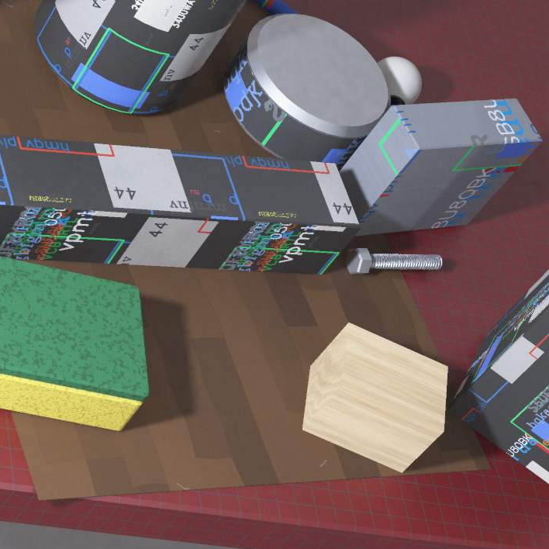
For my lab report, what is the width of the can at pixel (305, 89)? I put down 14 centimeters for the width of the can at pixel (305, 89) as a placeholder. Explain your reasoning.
Depth ≈ 98.9 cm
Endpoints: (243, 41), (365, 138)
Size in pixels = √((365 − 243)² + (138 − 41)²) = 156 px
Focal length ≈ 1920 px
True size = depth × size in pixels / focal length = 98.9 × 156 / 1920 = 8.0 cm
